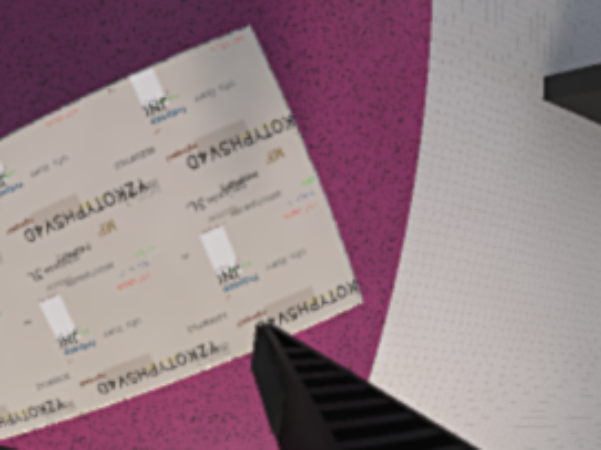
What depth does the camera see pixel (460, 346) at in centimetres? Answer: 132.3 cm
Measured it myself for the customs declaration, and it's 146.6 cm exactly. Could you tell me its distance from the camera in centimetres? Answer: 146.6 cm
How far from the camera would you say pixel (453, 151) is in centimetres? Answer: 139 cm
